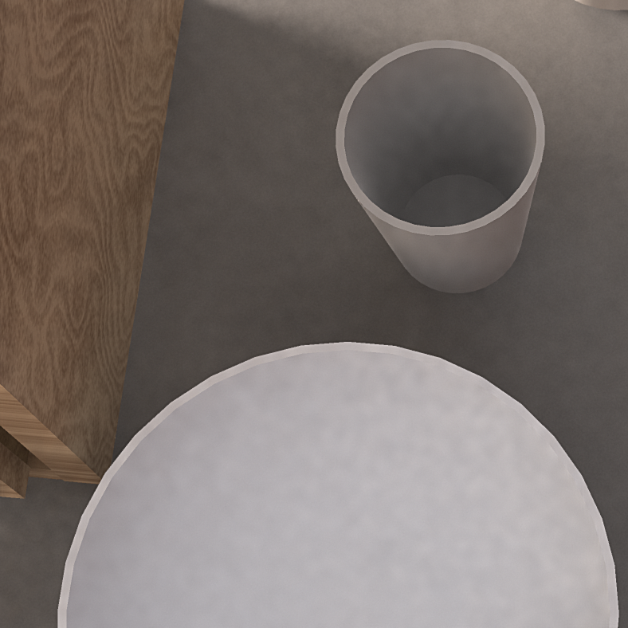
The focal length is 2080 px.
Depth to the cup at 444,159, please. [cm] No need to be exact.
About 81 centimetres.
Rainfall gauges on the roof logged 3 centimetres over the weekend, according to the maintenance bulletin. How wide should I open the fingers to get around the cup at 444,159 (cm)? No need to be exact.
About 7 centimetres.
